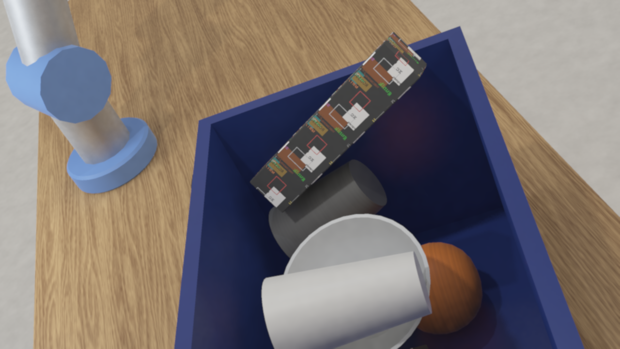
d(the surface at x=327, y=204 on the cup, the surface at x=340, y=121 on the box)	88 mm.
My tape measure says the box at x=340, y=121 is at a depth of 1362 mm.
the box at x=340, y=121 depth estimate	1362 mm.
